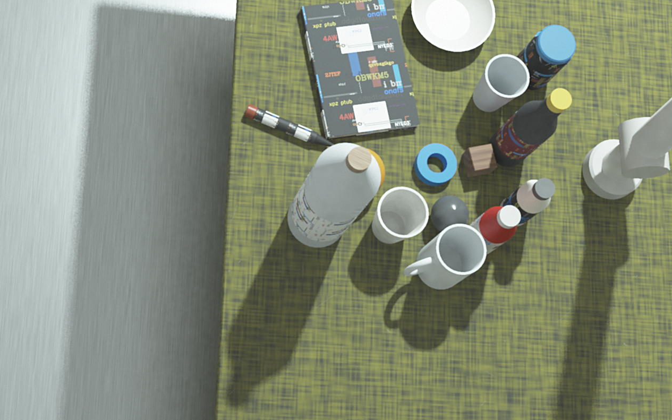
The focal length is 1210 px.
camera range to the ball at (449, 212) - 1.8 m.
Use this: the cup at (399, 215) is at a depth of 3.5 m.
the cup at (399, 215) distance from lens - 3.5 m.
